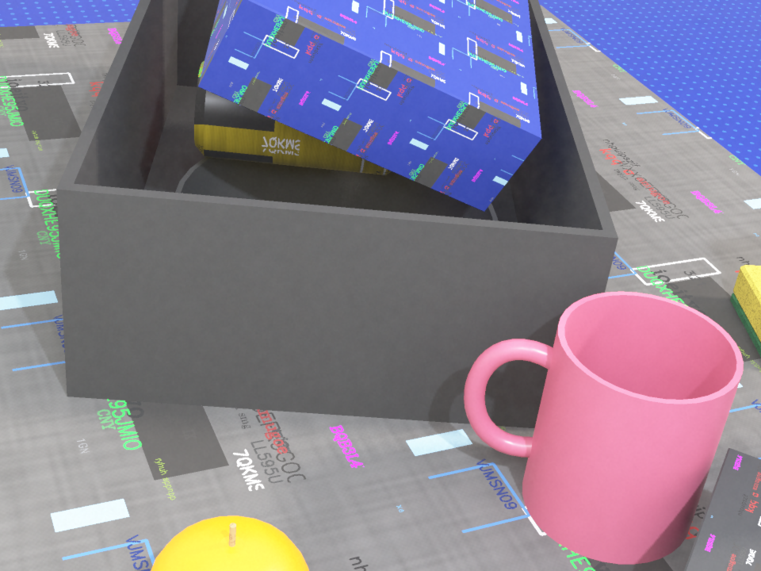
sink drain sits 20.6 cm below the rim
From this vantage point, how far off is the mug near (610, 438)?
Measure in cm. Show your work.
Actual size: about 11.8 cm
Opposite edges: (468, 374), (713, 457)
Size in the image = sqrt((713 - 468)^2 + (457 - 374)^2) = 259 px
Focal length: about 1200 px
Distance from the camera = focal length * actual size / size in the image = 1200 * 11.8 / 259 = 54.7 cm
